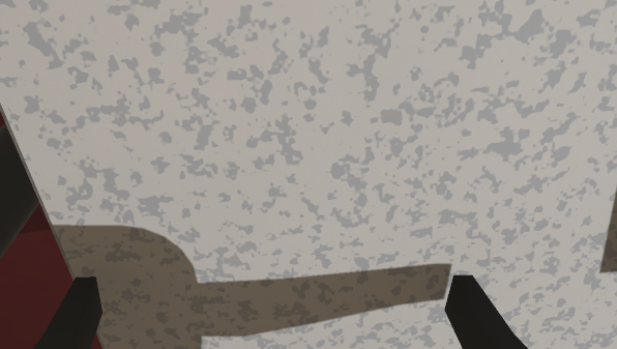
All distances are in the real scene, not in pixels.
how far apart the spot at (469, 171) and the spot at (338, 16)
Around 5.5 cm, point to point.
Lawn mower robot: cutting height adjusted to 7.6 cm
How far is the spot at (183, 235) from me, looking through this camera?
Estimated at 14.5 cm.
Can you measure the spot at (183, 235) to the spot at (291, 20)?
My estimate is 6.5 cm.
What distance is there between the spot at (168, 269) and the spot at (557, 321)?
I'd say 12.3 cm.
